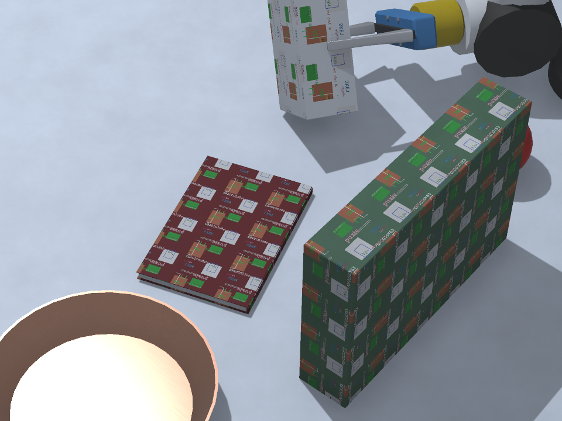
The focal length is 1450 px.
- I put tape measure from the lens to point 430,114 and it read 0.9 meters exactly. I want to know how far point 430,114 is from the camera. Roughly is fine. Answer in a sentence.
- Along the camera's viewing axis, point 430,114 is 0.9 meters out.
